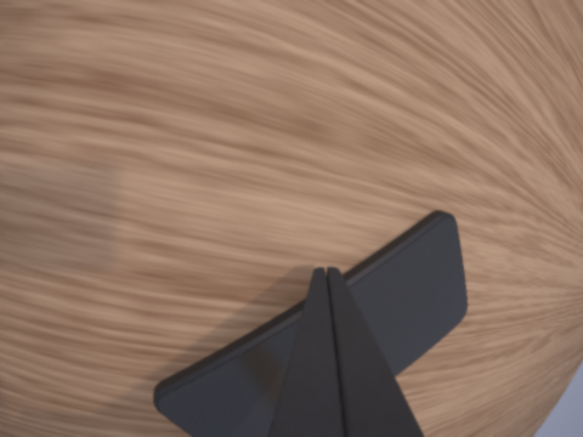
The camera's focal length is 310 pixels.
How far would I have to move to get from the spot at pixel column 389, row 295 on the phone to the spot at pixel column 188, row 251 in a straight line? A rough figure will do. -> Approximately 8 cm
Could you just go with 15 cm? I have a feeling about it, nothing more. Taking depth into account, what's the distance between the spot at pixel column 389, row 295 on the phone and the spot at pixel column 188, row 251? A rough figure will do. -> Approximately 8 cm
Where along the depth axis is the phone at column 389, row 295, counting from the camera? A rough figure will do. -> Approximately 12 cm
